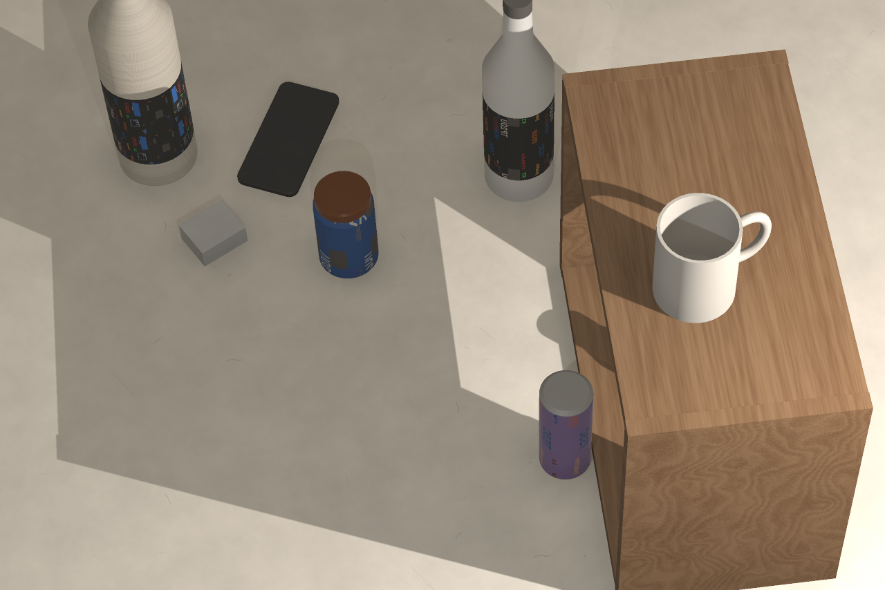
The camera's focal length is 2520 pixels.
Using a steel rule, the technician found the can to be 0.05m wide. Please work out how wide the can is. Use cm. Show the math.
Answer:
Physical size: about 5.0 cm (as stated)
There's nothing to calculate: the width is 5.0 cm.
